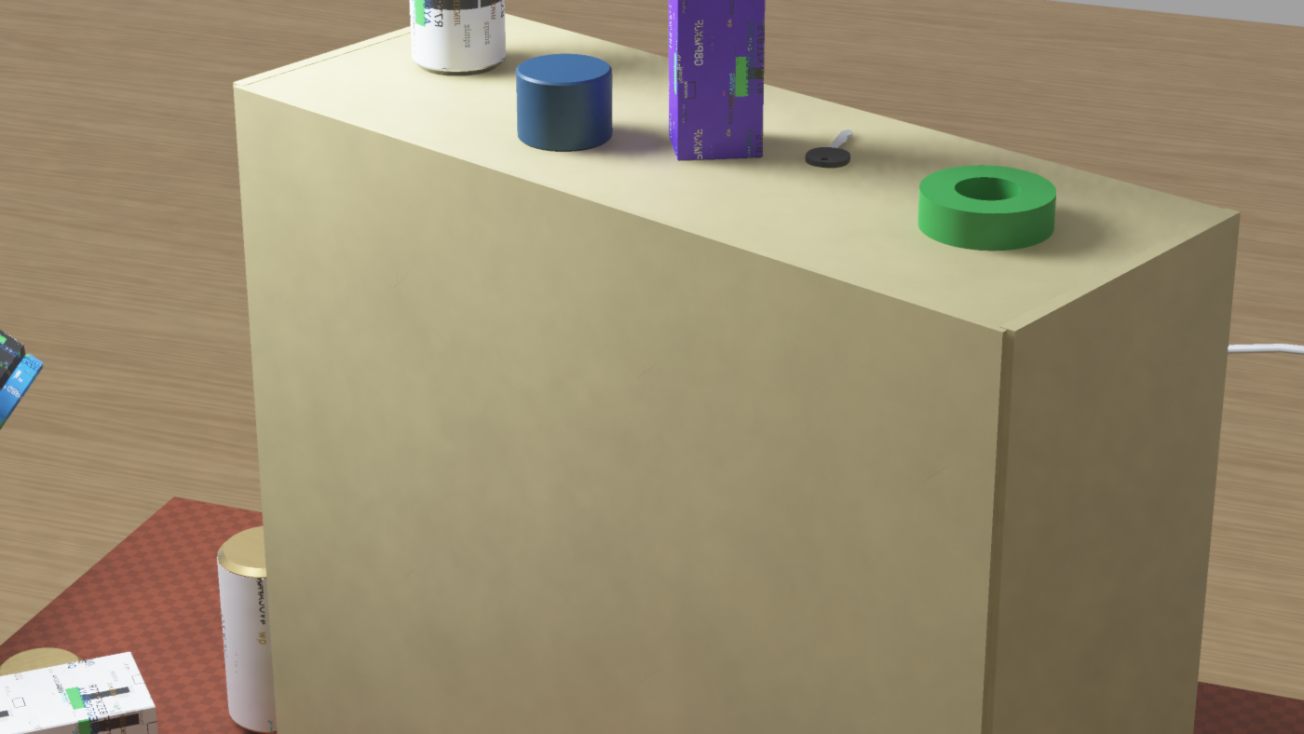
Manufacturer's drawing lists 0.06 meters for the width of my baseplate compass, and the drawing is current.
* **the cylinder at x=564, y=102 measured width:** 0.05 meters
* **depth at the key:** 1.44 meters
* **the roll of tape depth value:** 1.32 meters
